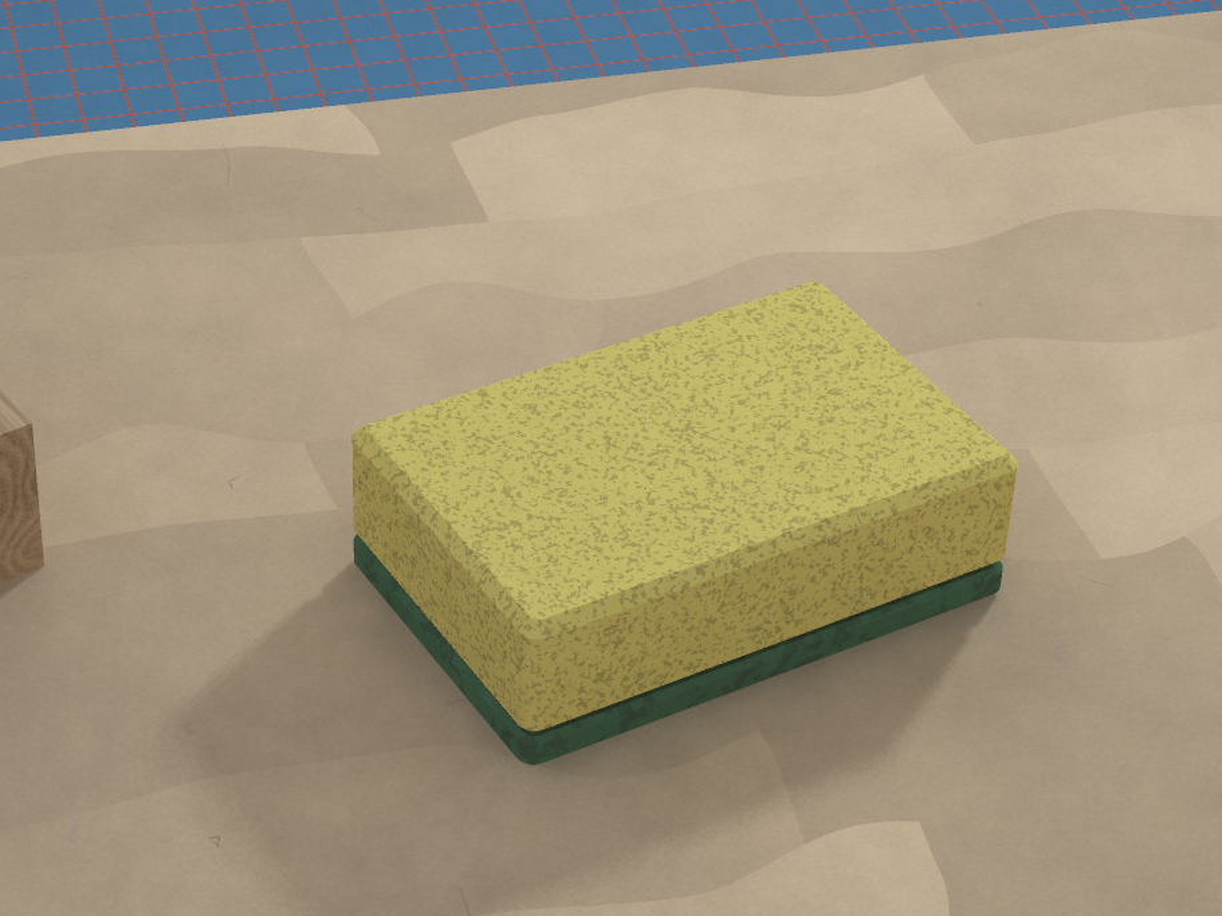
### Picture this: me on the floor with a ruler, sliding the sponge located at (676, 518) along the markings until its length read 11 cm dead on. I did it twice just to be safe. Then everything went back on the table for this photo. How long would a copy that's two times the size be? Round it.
22 cm

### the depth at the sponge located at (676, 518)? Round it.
around 60 cm

